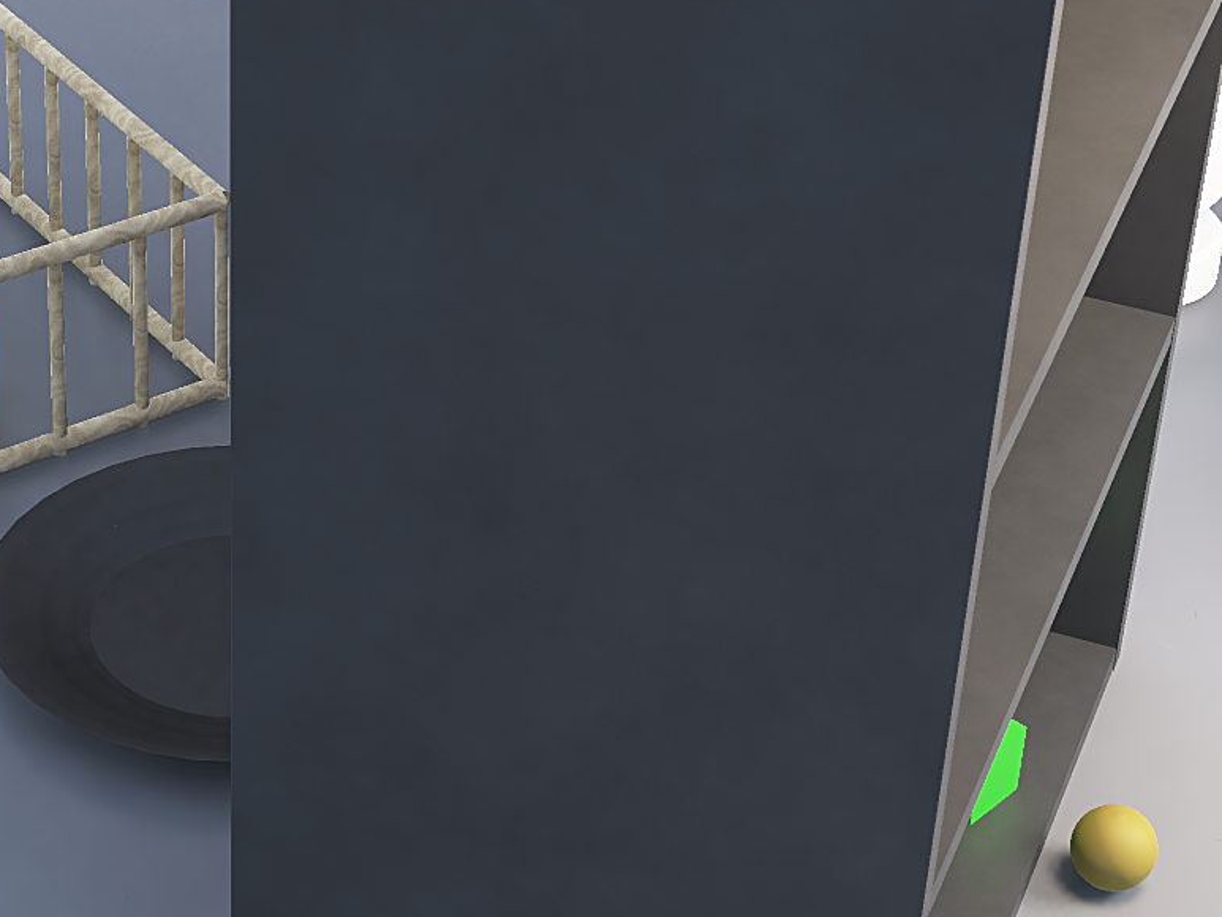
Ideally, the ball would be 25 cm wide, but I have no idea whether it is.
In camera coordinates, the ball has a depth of 161 cm.
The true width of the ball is 4 cm.
